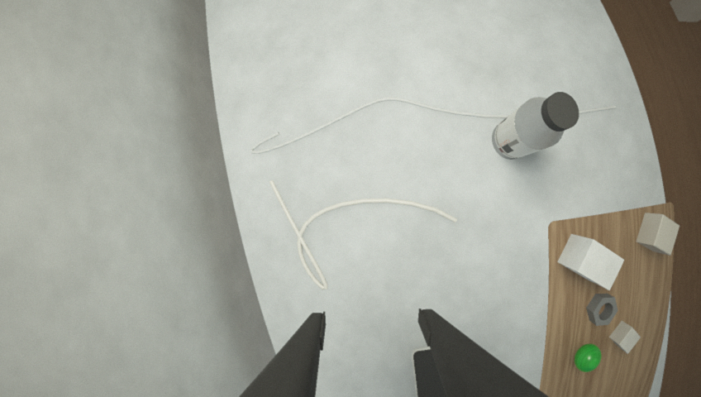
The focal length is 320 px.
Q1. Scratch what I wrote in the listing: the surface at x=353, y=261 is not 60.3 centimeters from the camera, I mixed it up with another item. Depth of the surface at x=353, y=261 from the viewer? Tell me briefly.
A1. 38.2 centimeters from the camera.

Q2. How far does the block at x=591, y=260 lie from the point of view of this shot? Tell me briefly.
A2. Roughly 27.7 centimeters from the viewpoint.

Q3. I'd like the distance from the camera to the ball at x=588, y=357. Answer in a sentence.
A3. The camera is 29.2 centimeters from the ball at x=588, y=357.

